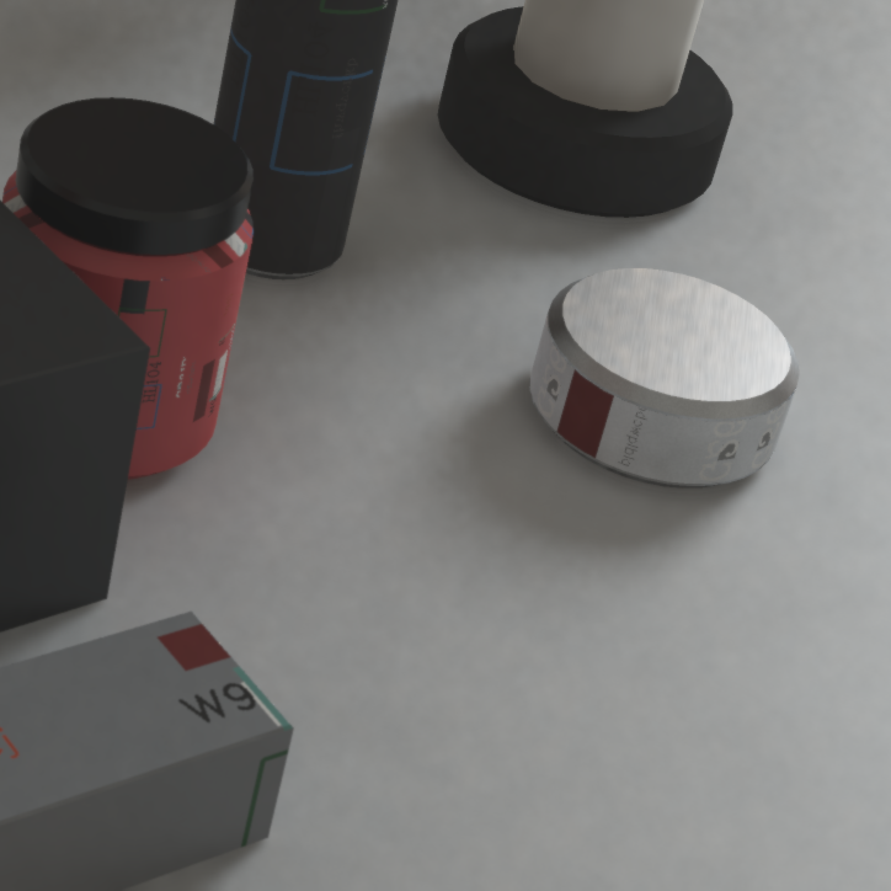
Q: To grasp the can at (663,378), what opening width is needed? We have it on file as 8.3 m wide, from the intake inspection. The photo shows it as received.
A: I think there's been a mix-up: it looks like 8.3 centimetres, not 8.3 m.
